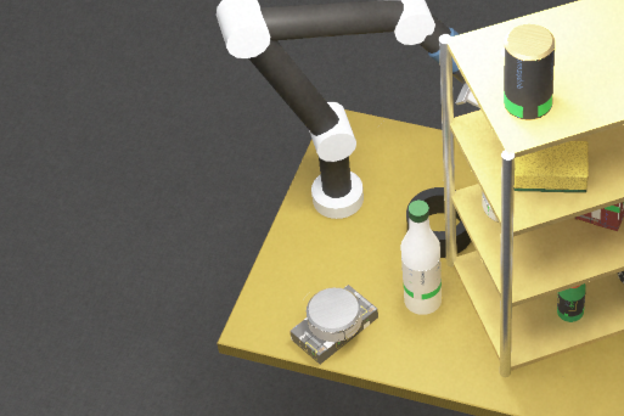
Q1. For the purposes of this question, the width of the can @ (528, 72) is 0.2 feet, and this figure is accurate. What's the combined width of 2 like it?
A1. 0.4 feet.

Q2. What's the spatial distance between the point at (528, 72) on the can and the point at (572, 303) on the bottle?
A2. 1.7 feet.

